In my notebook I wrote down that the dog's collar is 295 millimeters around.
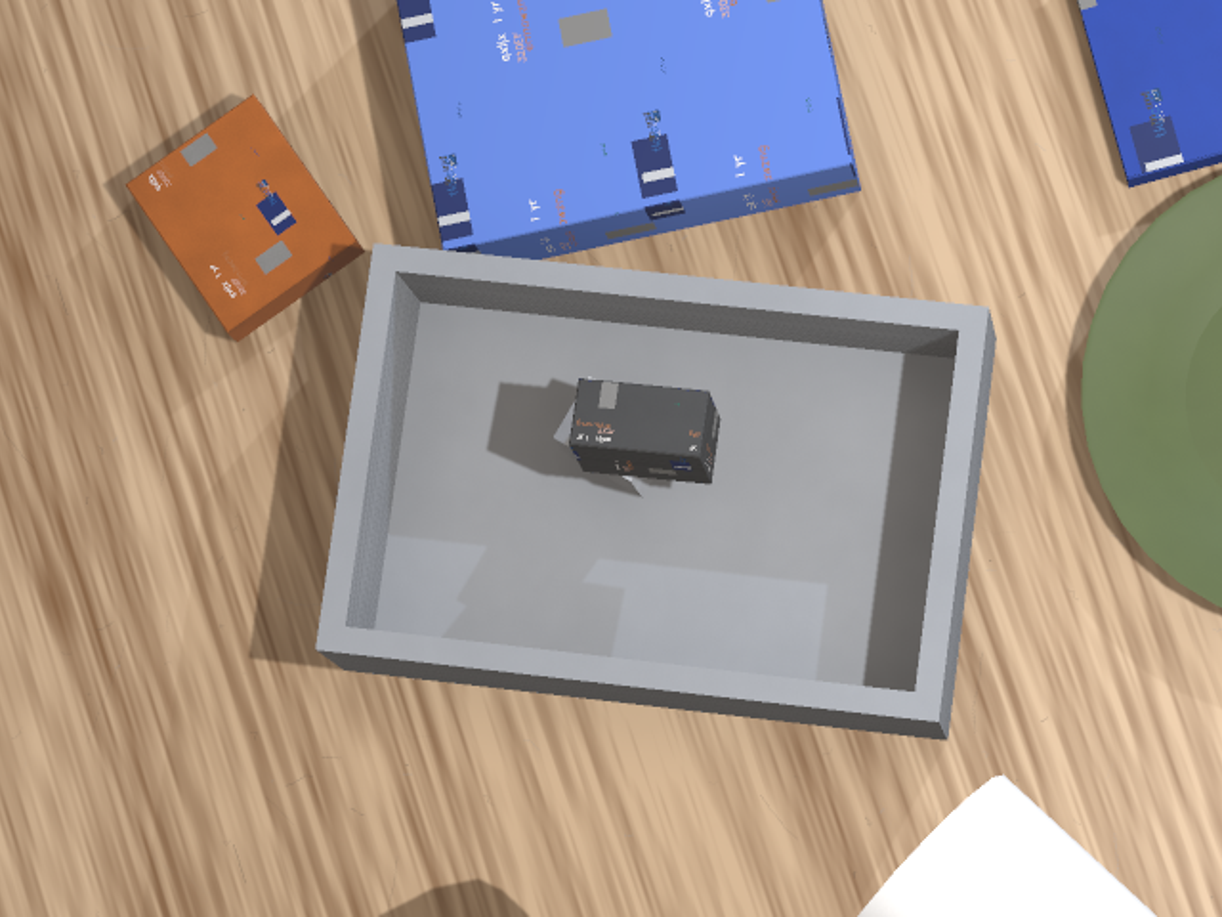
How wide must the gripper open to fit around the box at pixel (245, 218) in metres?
0.08 metres
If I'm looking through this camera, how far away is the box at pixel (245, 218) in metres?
2.35 metres
